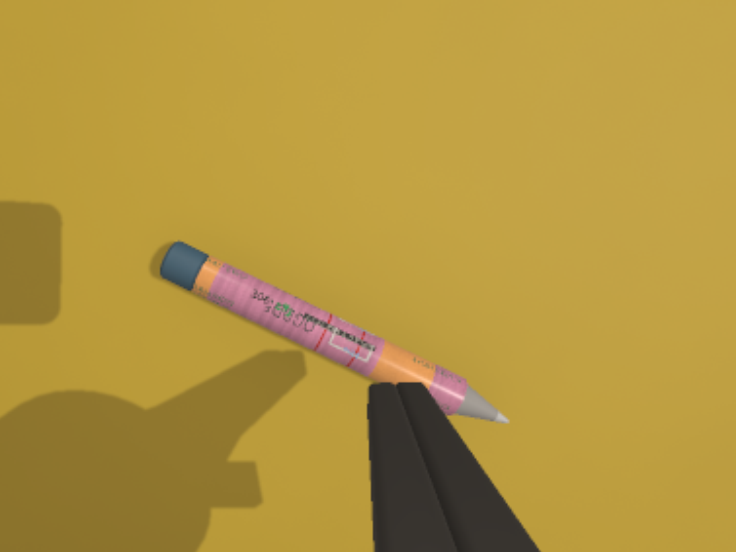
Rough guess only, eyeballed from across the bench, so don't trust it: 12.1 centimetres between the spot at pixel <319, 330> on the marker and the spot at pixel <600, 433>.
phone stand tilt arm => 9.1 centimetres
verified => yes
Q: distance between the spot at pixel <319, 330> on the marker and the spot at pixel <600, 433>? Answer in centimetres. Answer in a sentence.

Taking depth into account, the spot at pixel <319, 330> on the marker and the spot at pixel <600, 433> are 9.8 centimetres apart.

